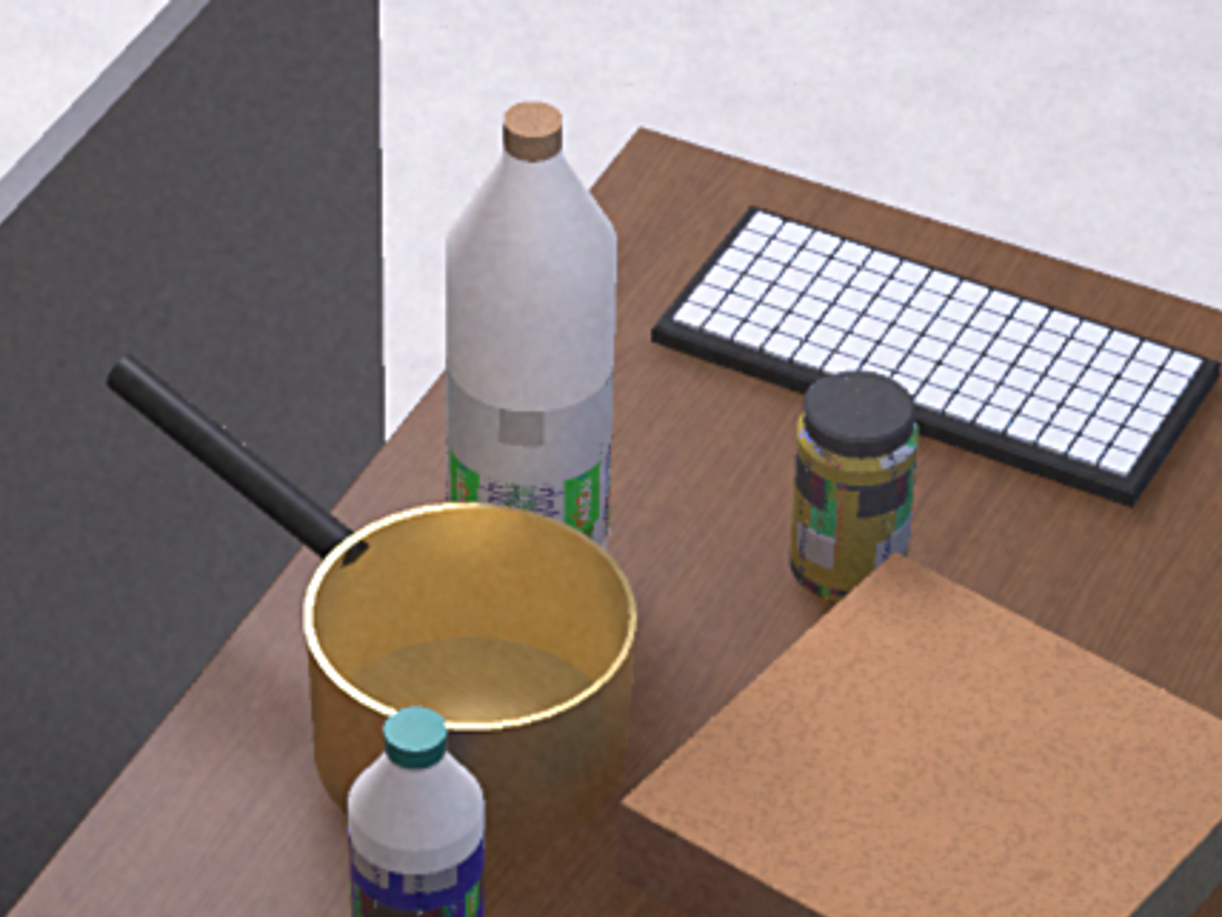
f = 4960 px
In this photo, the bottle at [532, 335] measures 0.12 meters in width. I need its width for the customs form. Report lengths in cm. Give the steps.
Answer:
True span ≈ 12.0 cm (as stated)
So the width is 12.0 cm.
